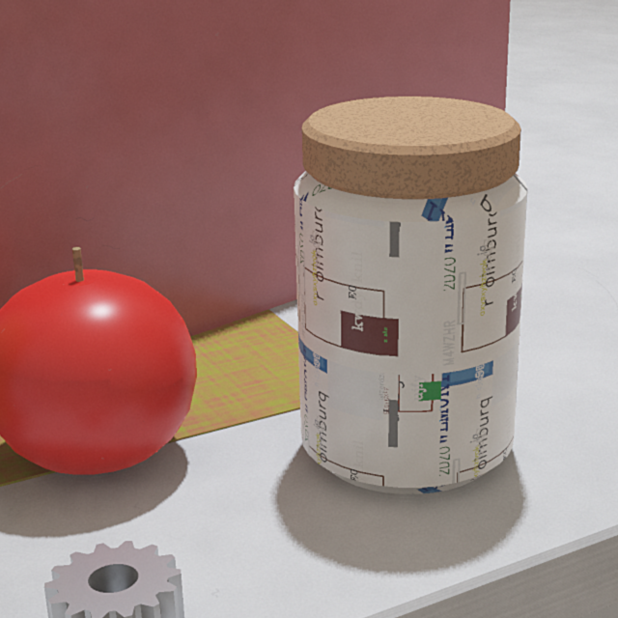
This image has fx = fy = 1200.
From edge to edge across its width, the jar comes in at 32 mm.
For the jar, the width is 32 mm.
